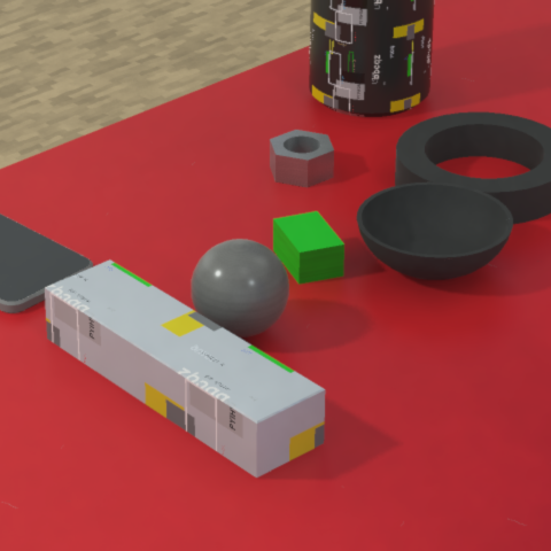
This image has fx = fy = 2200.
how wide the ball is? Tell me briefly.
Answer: Close to 0.2 feet.
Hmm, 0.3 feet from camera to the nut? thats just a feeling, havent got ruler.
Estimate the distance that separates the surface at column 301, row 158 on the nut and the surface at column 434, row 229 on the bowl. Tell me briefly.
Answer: Estimated: 0.3 feet.
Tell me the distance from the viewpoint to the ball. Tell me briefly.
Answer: Around 4.1 feet.
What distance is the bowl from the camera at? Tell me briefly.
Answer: Depth: 4.5 feet.
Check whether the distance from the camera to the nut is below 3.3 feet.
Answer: no
